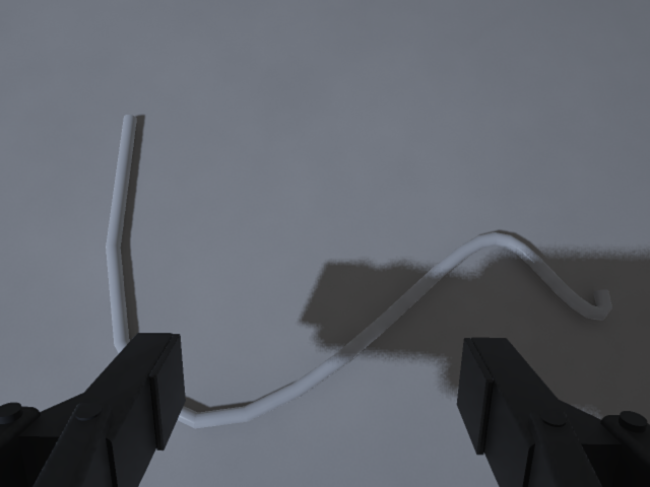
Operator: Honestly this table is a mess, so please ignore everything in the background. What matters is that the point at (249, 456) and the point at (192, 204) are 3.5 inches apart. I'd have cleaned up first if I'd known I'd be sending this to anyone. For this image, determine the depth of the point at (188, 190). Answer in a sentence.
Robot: It's 7.4 inches away.
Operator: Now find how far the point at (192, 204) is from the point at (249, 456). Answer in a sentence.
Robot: I get 3.5 inches.
